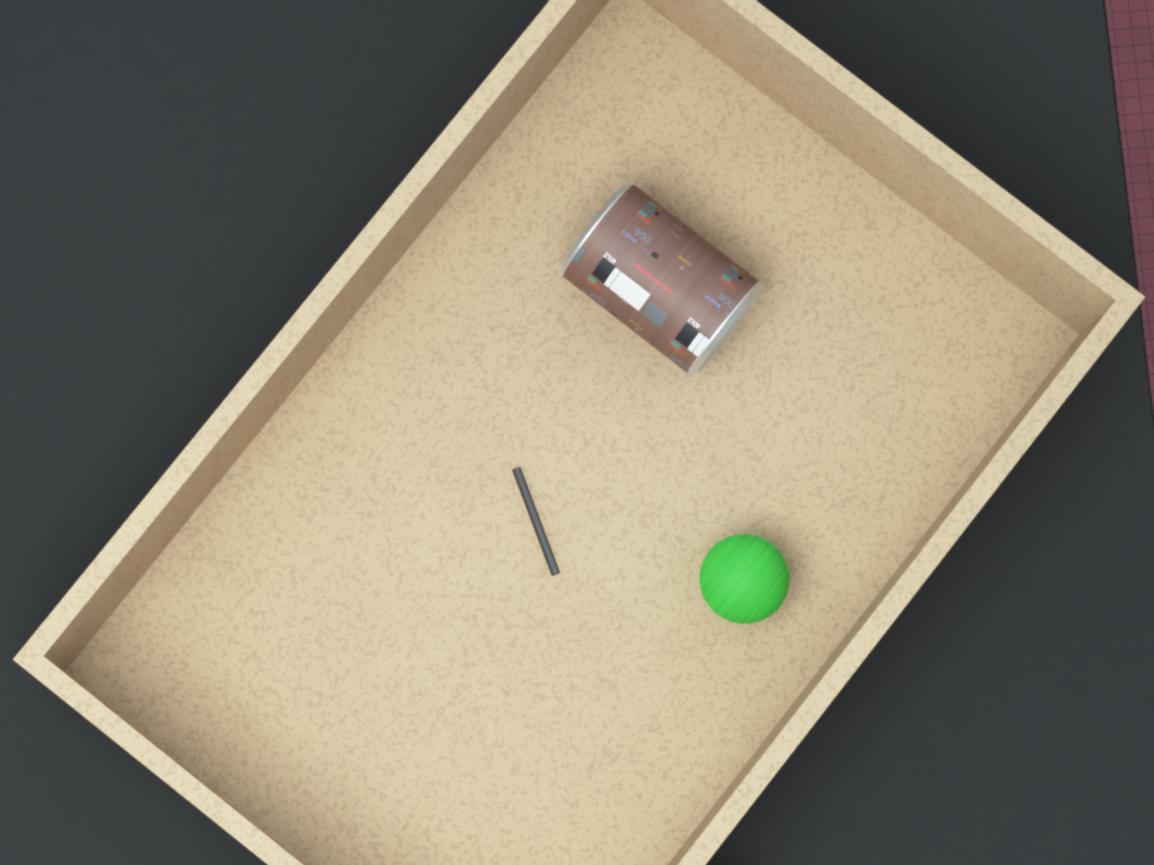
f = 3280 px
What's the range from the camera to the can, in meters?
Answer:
That's 2.05 m.
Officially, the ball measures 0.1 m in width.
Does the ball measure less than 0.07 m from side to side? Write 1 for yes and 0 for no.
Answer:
0
